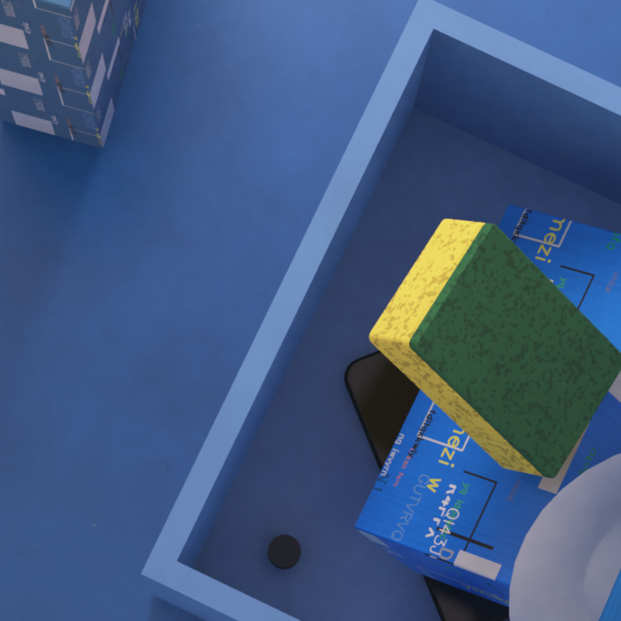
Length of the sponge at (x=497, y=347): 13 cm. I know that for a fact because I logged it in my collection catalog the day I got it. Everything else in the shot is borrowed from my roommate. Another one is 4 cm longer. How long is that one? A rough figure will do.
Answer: 17 cm
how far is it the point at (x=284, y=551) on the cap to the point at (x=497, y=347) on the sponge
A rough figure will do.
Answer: 24 cm
